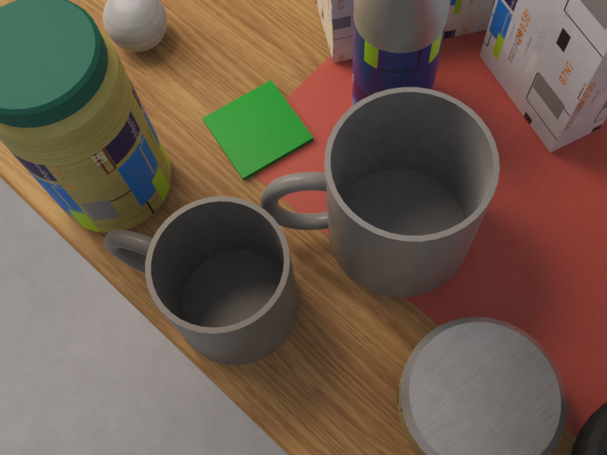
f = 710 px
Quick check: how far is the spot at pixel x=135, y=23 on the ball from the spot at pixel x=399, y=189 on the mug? approx. 205 mm
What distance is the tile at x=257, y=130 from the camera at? approx. 469 mm
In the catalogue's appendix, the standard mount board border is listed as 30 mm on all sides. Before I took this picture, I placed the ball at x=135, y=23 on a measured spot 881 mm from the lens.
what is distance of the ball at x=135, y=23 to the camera 881 mm
